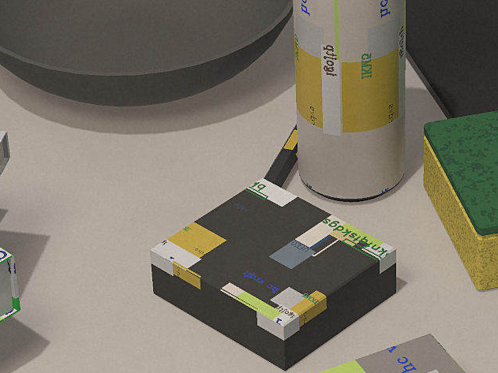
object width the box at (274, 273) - 91 millimeters
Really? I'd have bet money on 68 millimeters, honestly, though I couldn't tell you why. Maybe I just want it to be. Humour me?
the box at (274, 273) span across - 91 millimeters
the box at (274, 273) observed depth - 1064 millimeters
